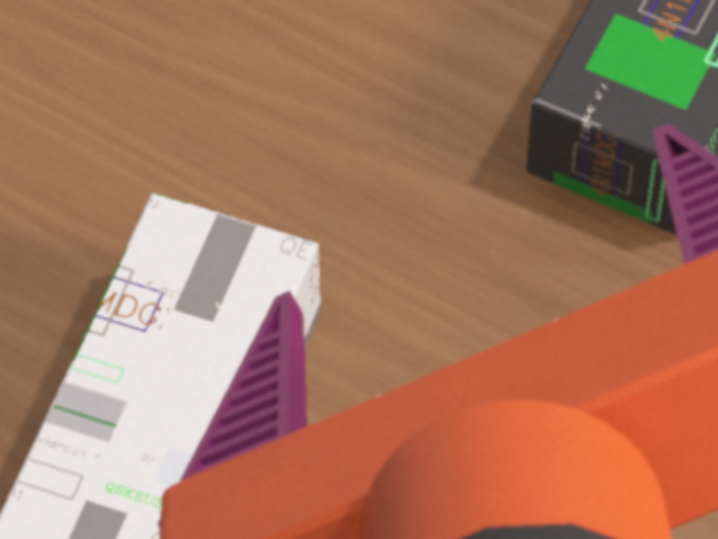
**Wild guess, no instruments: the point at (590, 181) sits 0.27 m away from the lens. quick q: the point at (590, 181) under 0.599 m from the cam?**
No.

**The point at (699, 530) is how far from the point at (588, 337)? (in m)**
0.265 m.

